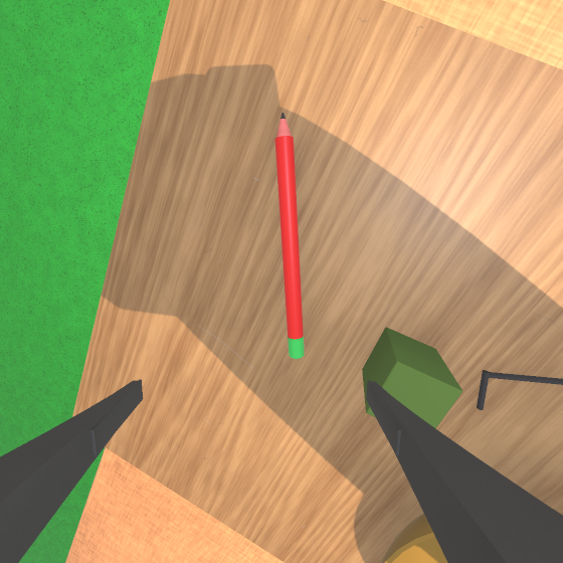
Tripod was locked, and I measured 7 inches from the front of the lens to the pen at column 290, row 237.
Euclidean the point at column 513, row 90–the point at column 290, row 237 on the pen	5.6 inches
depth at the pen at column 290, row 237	7 inches
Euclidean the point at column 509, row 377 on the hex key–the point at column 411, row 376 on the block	3.3 inches
